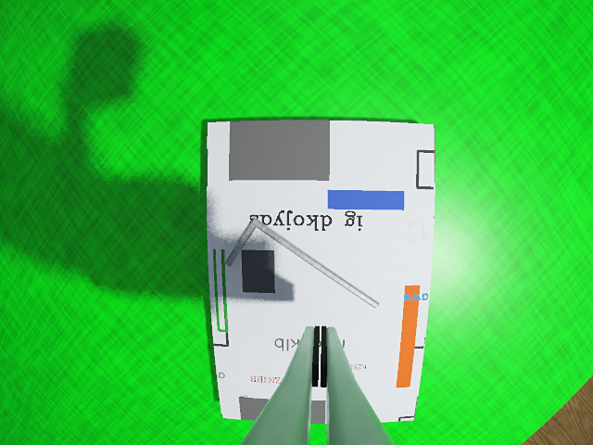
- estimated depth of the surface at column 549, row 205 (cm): 19
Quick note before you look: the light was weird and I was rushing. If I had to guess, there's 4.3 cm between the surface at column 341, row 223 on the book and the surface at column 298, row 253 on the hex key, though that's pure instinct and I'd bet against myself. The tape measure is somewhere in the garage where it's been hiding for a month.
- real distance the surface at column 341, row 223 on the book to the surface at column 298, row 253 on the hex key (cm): 2.7
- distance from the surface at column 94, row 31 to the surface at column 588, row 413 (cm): 188.6
